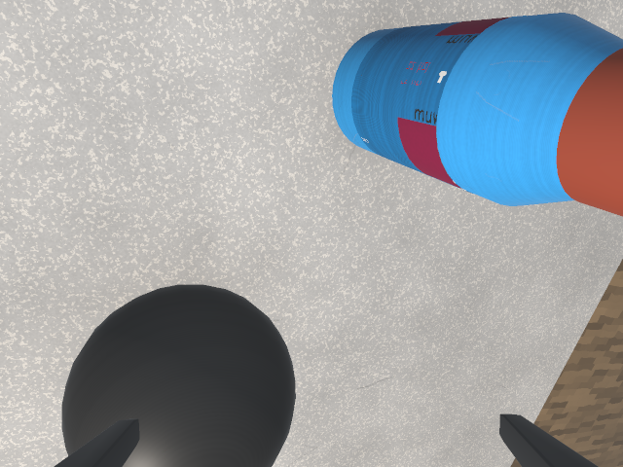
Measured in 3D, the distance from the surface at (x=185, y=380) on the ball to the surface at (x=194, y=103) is 8.2 cm.
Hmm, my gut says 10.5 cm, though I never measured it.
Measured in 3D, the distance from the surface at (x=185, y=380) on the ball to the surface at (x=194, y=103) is 8.2 cm.
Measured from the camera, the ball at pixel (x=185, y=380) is 9.9 cm away.
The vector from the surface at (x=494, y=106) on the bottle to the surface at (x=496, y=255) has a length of 14.3 cm.
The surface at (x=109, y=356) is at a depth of 10.3 cm.
